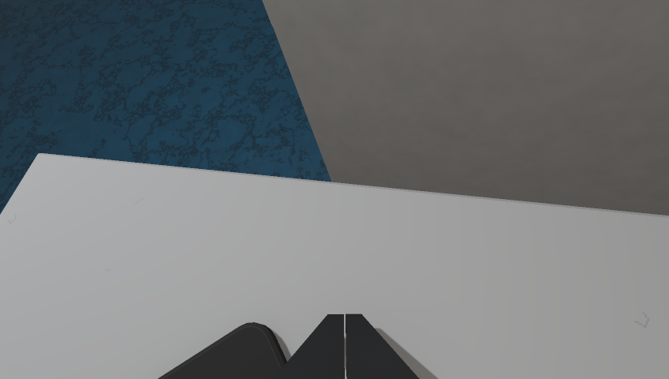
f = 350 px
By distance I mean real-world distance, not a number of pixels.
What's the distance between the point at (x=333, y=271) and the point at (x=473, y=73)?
51.2 cm
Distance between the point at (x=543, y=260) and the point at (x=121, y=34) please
192.5 cm
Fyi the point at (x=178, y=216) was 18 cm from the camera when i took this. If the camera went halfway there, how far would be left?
9 cm
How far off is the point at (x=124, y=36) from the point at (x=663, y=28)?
179.1 cm
